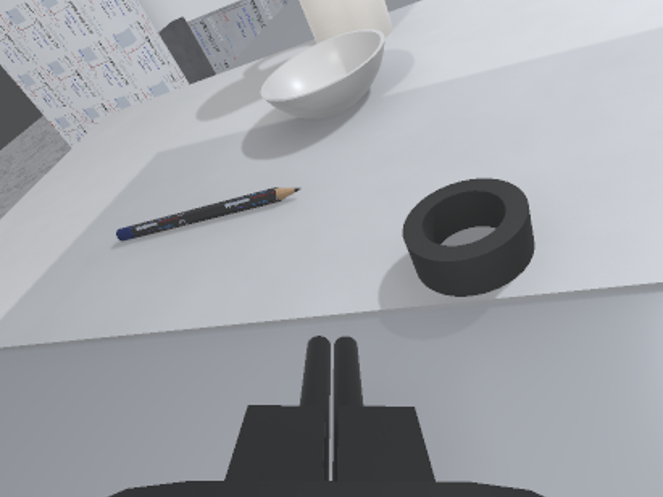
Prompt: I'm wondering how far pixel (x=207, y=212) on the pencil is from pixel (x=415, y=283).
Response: 0.161 m

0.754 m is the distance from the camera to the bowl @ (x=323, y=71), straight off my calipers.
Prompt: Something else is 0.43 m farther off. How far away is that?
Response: 1.184 m

